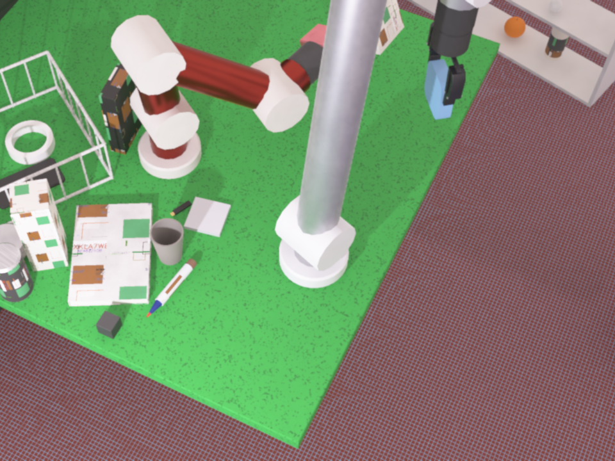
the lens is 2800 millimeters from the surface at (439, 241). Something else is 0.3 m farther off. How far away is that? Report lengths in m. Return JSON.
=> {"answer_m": 3.1}
